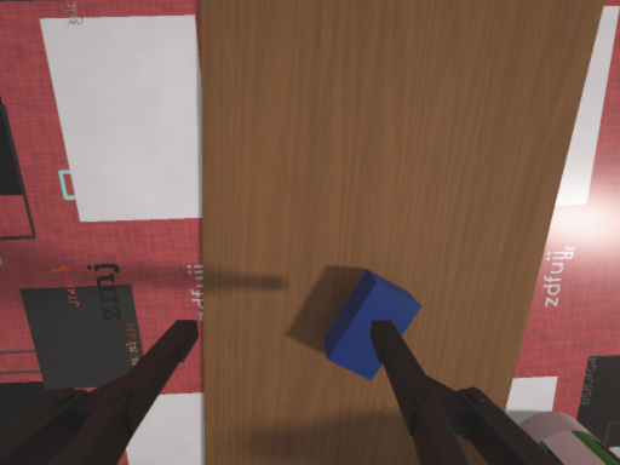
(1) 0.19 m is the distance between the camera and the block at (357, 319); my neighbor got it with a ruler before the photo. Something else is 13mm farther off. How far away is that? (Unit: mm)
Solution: 203
